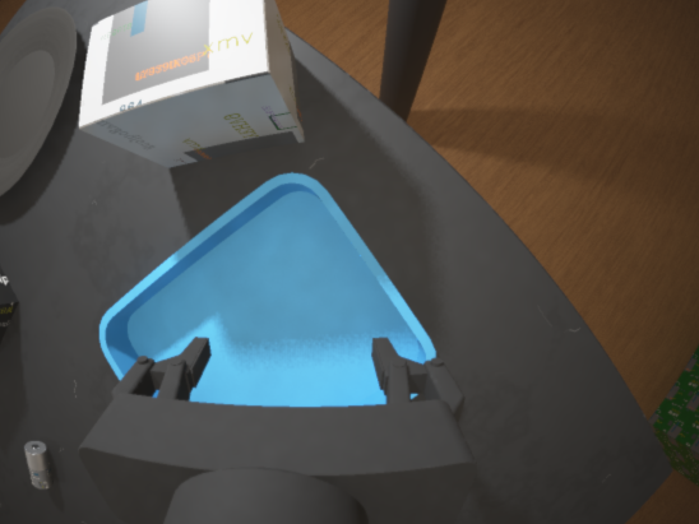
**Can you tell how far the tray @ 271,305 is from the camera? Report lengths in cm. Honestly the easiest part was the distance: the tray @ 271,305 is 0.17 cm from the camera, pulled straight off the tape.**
Roughly 22.6 cm. The 0.17 cm figure must have the wrong number or unit.

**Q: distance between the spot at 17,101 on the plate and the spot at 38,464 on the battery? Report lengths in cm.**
about 38.4 cm

